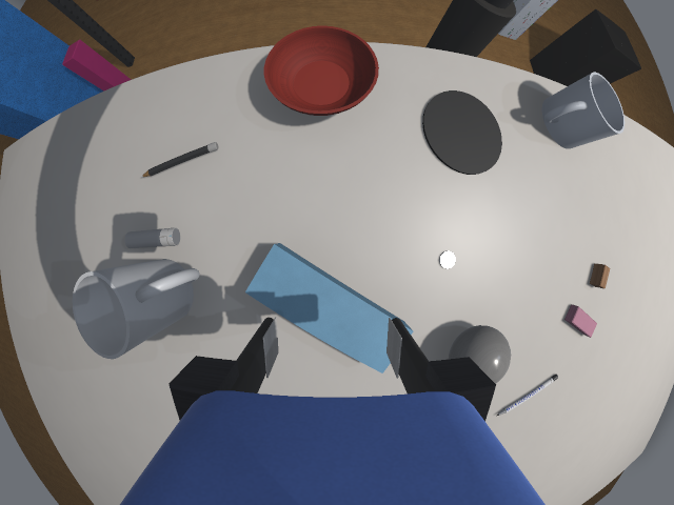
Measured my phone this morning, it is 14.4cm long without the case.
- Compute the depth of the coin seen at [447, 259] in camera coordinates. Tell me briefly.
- Somewhere near 26.4cm.
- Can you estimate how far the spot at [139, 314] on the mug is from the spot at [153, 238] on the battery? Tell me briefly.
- That's roughly 10.1cm.
